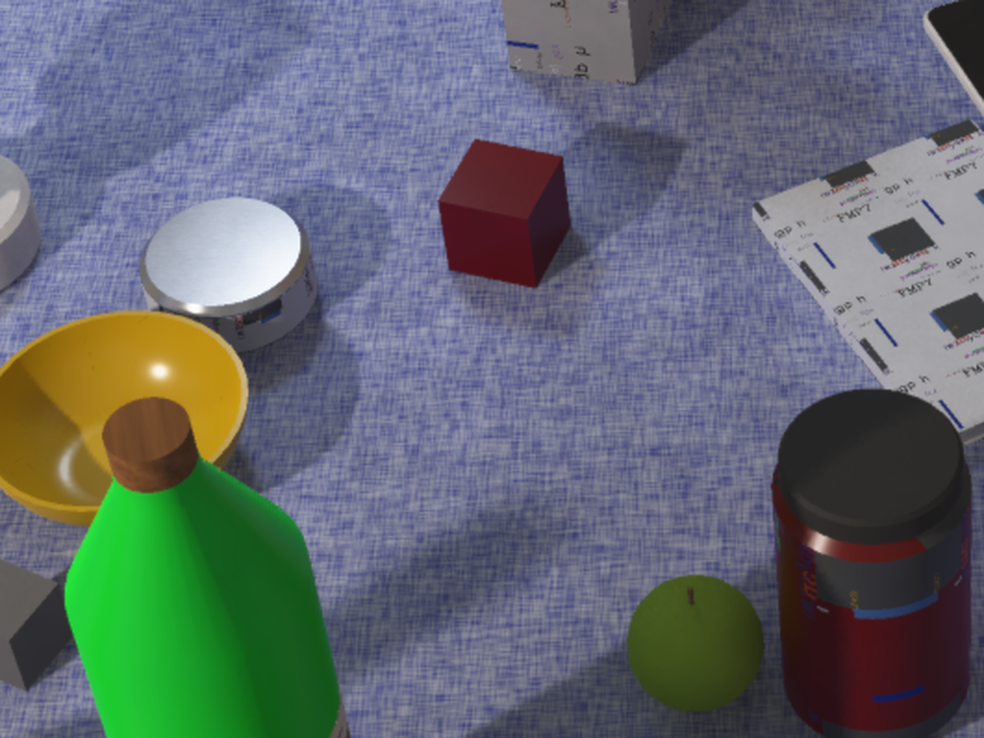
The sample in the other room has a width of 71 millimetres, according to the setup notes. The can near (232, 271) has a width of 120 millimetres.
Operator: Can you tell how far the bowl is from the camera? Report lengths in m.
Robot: 1.98m
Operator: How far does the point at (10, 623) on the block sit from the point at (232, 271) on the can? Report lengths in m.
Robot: 0.32m
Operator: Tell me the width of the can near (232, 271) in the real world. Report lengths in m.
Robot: 0.12m
